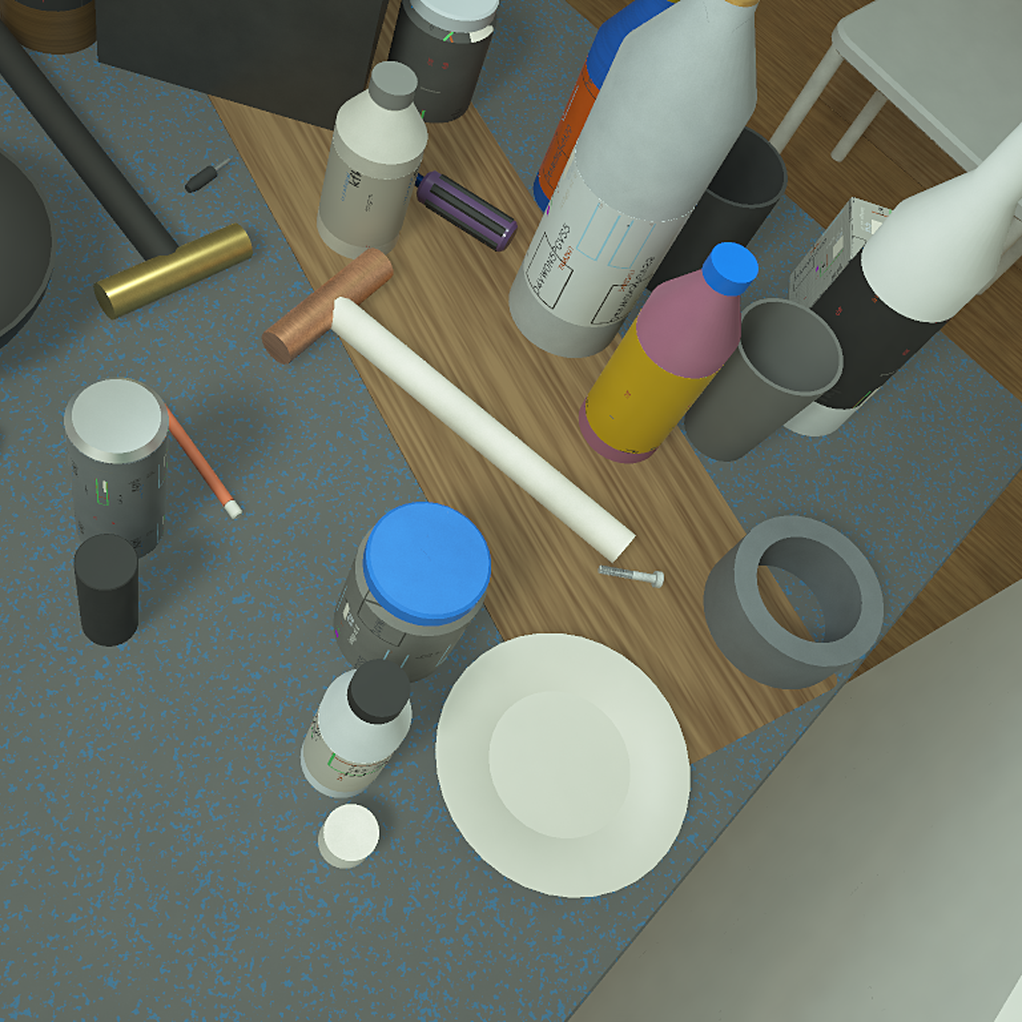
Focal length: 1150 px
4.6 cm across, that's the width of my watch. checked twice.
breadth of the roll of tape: 12 cm.
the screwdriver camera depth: 87 cm.
